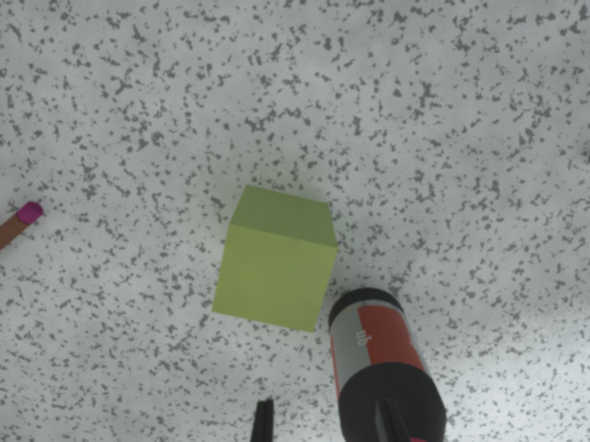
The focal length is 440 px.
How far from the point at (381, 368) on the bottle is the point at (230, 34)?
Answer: About 17.3 cm
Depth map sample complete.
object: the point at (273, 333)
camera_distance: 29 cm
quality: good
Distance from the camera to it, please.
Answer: 29 cm
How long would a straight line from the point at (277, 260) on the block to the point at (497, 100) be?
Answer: About 15.1 cm
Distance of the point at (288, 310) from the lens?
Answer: About 20.6 cm
